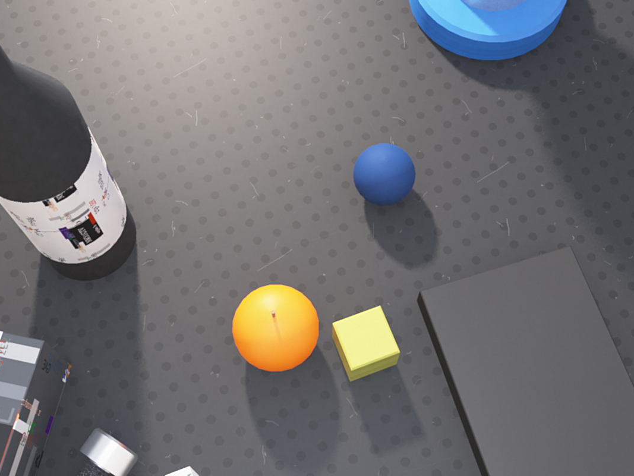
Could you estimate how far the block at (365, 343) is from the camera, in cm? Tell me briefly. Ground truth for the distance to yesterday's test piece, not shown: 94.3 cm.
Close to 65.1 centimeters.
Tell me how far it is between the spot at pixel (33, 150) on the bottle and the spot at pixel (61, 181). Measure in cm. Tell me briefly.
Just about 3.8 centimeters.
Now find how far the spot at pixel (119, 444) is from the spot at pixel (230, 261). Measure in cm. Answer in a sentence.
I get 16.9 centimeters.
